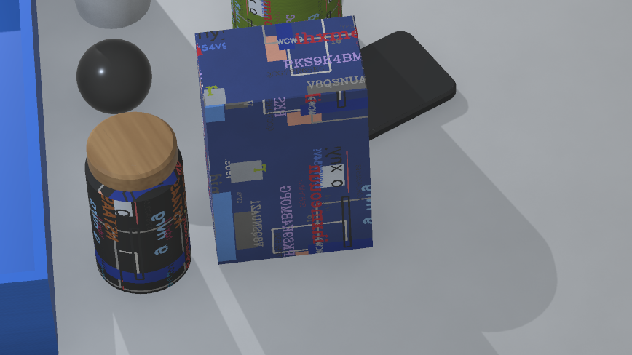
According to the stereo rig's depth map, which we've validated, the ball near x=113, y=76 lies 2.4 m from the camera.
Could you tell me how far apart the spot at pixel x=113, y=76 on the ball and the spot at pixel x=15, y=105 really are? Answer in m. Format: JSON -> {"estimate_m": 0.08}
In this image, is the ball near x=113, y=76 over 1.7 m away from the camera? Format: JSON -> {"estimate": true}
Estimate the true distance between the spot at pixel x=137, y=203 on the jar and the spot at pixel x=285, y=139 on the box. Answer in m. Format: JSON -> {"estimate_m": 0.1}
